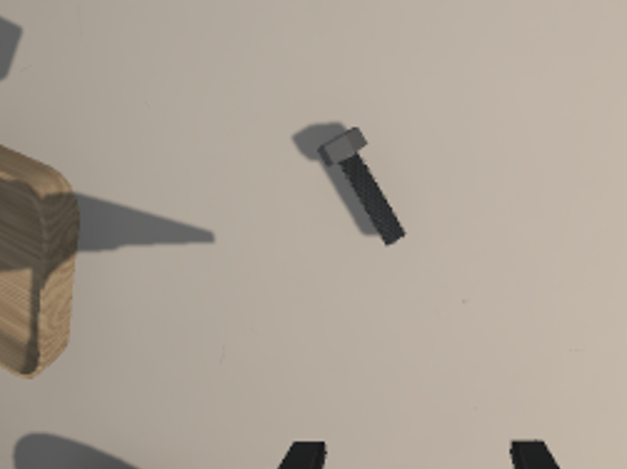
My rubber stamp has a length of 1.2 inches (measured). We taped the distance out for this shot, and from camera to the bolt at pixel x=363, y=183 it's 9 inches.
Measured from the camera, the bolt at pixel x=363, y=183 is 9 inches away.
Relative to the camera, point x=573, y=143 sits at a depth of 8.4 inches.
